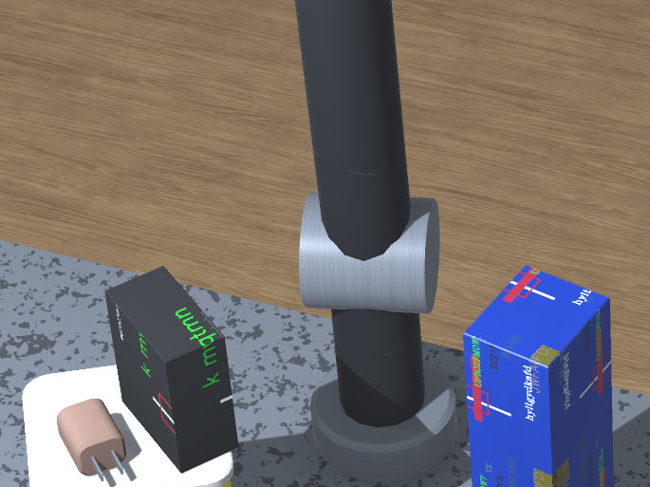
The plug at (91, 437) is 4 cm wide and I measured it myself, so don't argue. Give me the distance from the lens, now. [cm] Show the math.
Physical span ≈ 4.0 cm (your figure)
Opposite edges: (69, 454), (117, 428)
Span in the image = sqrt((117 - 69)^2 + (454 - 428)^2) = 55 px
Focal length ≈ 3450 px
Distance from the camera = focal length * physical span / span in the image = 3450 * 4.0 / 55 = 250.9 cm
